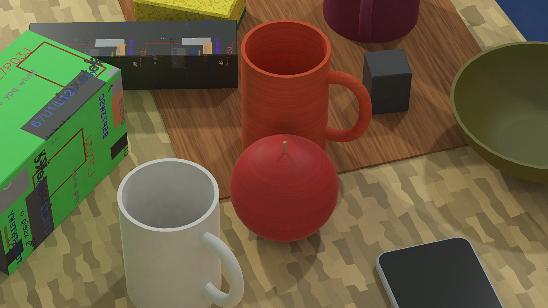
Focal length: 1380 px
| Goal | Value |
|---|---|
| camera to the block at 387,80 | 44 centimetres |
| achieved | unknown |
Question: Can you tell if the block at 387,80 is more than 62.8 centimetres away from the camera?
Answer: Yes

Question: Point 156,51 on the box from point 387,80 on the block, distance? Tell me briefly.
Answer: About 19.4 centimetres, straight-line.

